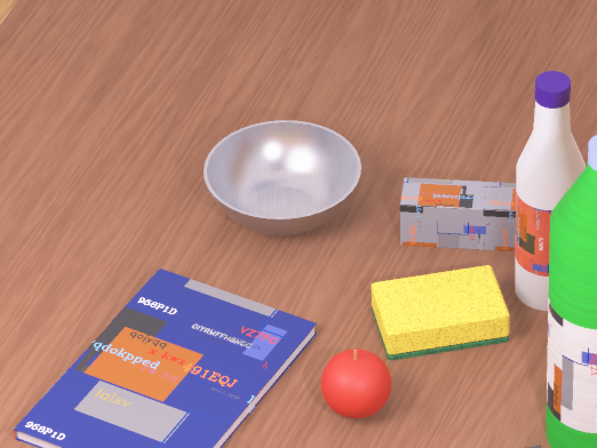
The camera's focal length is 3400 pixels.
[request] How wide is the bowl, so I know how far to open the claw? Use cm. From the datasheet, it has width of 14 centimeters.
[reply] 14 centimeters
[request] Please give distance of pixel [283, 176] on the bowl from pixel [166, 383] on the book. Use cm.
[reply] 30 centimeters
